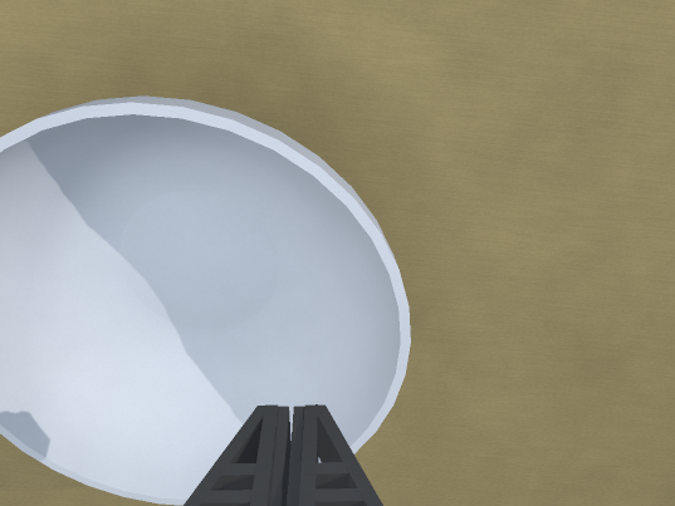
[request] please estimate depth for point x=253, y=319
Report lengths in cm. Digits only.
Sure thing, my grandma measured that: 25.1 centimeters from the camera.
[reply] 25.1
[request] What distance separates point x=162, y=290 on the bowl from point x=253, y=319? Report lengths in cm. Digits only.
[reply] 3.4
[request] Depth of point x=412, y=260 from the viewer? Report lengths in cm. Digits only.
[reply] 24.2
